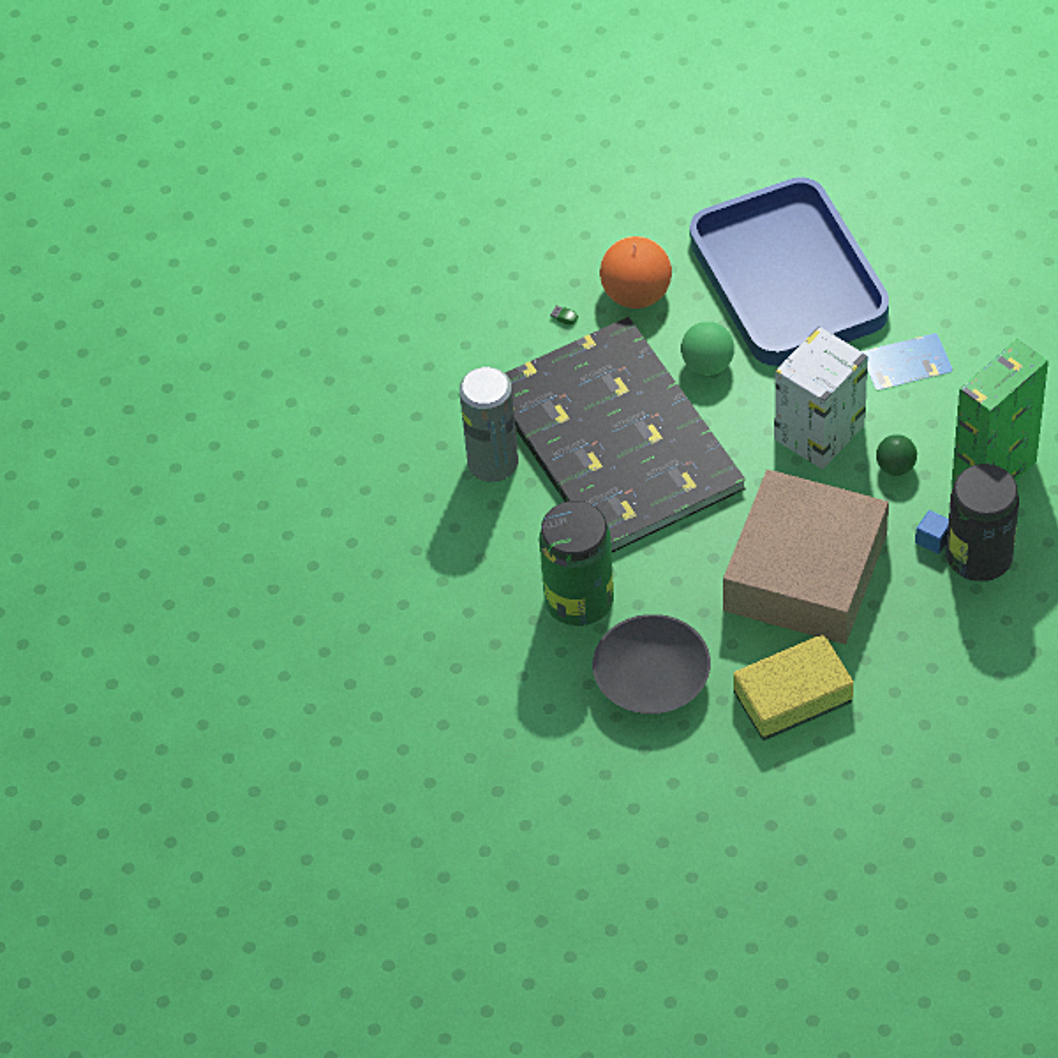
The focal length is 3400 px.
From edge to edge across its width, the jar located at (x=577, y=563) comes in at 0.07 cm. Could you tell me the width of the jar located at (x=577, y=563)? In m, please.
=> 0.07 cm can't be right. It looks like about 0.07 m.
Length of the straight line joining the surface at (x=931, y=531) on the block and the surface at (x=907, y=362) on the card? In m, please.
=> about 0.24 m
